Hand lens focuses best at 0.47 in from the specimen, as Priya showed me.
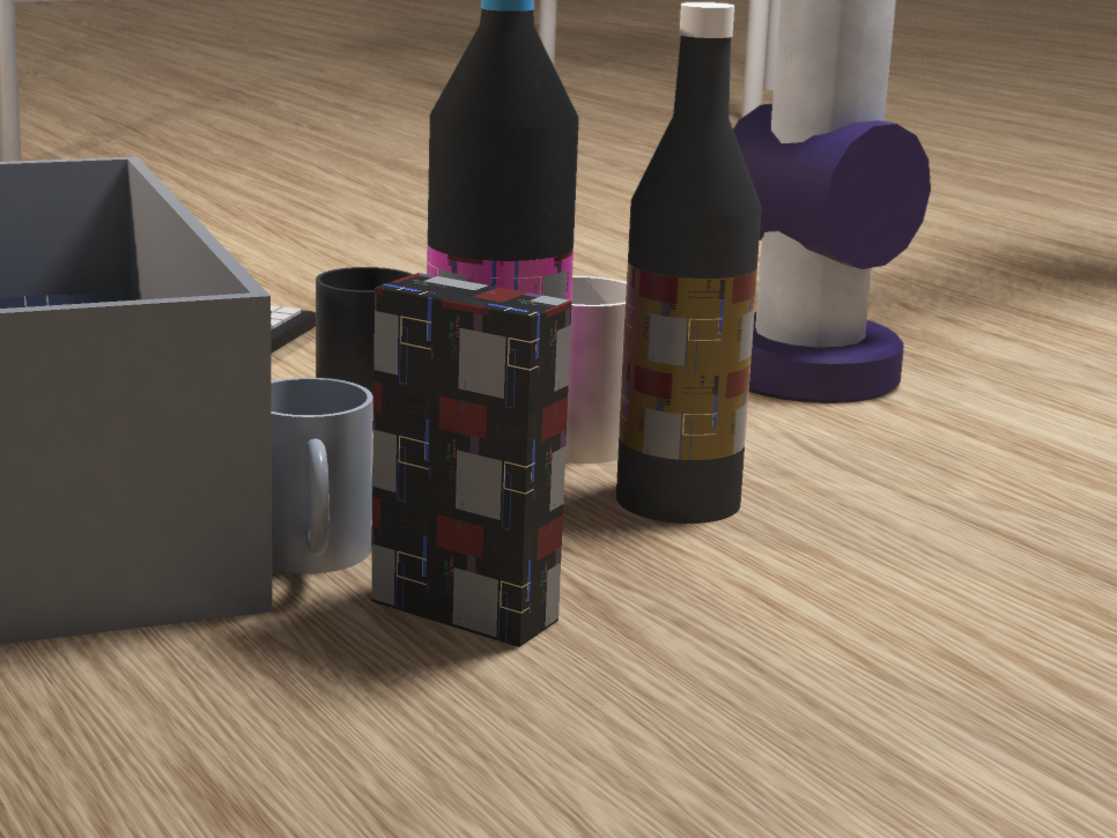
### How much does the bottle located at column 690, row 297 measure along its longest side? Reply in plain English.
It's 12 in long.

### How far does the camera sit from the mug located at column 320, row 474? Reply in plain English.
36.1 in.

